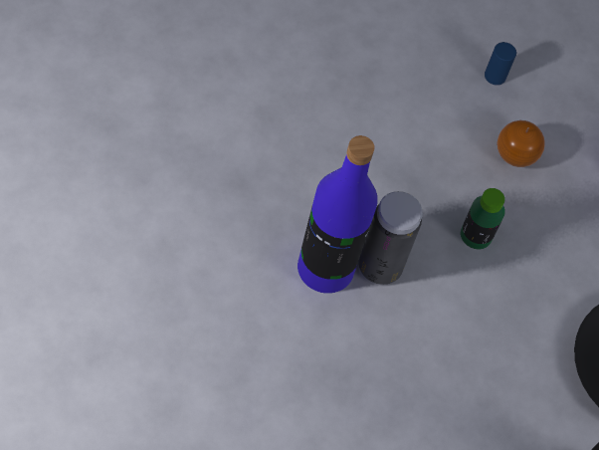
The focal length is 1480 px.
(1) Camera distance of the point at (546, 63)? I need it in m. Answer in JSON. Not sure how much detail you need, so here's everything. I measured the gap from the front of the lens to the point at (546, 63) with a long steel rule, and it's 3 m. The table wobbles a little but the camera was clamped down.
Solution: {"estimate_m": 3}
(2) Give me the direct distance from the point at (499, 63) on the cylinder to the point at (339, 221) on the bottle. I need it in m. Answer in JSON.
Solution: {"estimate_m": 0.62}
